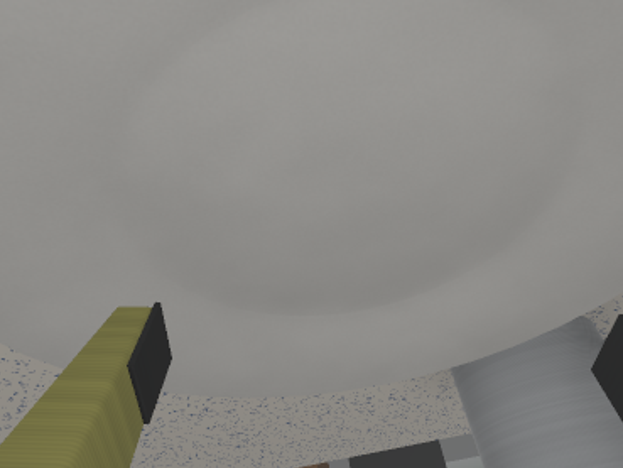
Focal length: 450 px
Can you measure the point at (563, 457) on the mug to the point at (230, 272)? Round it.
About 0.14 metres.
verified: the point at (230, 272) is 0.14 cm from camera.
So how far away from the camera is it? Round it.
I think there's been a mix-up: it looks like 0.14 metres, not 0.14 cm.
